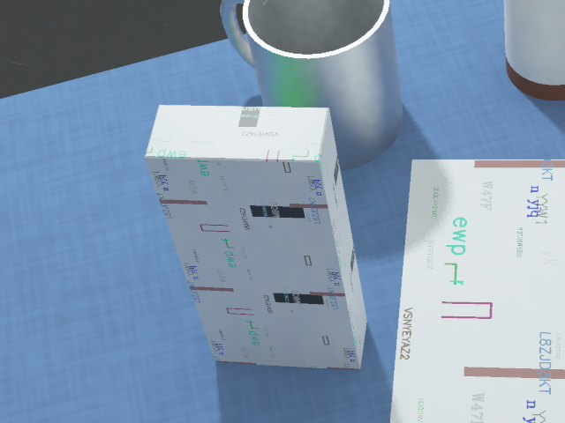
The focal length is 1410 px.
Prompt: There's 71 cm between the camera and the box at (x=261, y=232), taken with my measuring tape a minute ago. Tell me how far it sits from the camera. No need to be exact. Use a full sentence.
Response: The distance between the lens and the box at (x=261, y=232) is 71 cm.

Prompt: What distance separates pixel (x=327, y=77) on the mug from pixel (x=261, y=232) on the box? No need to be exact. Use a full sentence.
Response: The vector from pixel (x=327, y=77) on the mug to pixel (x=261, y=232) on the box has a length of 15 cm.

